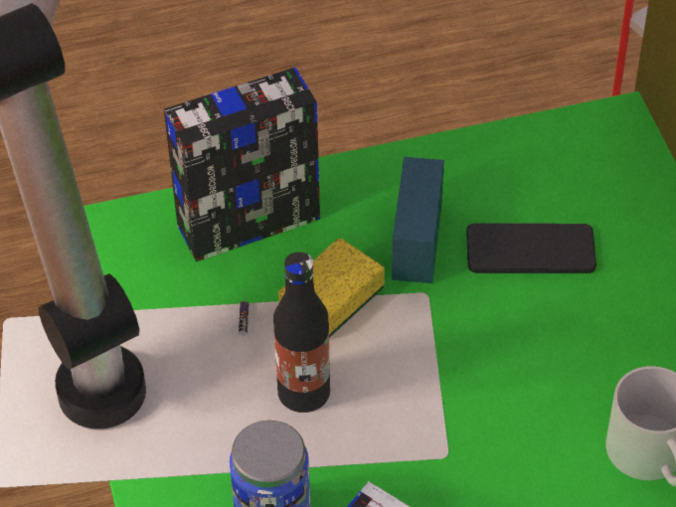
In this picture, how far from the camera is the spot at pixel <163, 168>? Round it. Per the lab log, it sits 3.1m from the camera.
The spot at pixel <163, 168> is at a depth of 3.1m.

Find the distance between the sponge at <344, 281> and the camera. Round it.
The sponge at <344, 281> has a depth from the camera of 2m.

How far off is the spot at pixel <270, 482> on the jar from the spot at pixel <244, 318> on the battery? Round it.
A string stretched from the spot at pixel <244, 318> on the battery to the spot at pixel <270, 482> on the jar would measure 0.3m.

